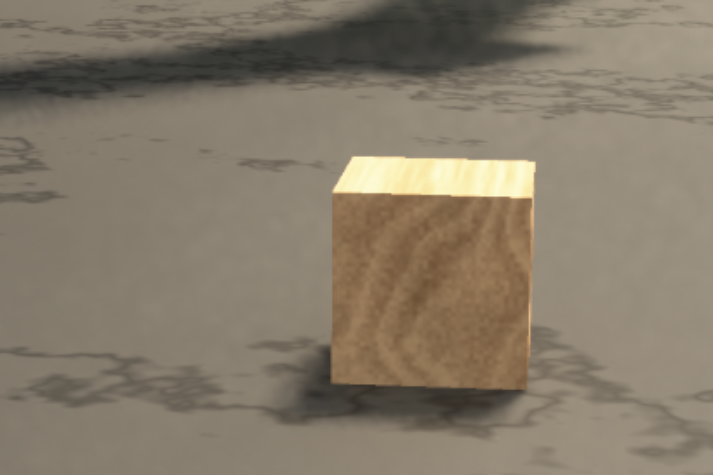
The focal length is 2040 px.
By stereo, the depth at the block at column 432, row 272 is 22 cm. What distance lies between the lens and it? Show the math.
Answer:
Distance ≈ 22.0 cm (given)
So the depth is 22.0 cm.
